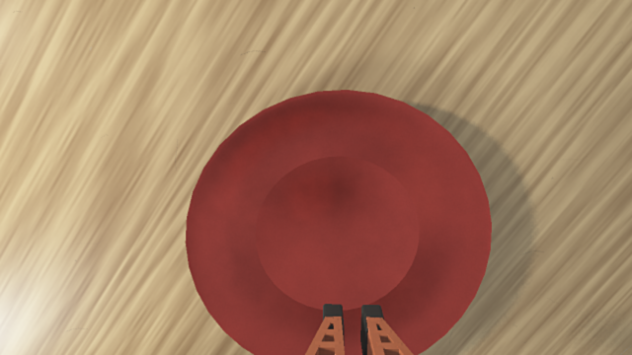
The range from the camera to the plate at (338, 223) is 26 centimetres.
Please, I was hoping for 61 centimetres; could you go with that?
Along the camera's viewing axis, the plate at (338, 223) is 26 centimetres out.
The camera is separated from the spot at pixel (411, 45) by 24 centimetres.
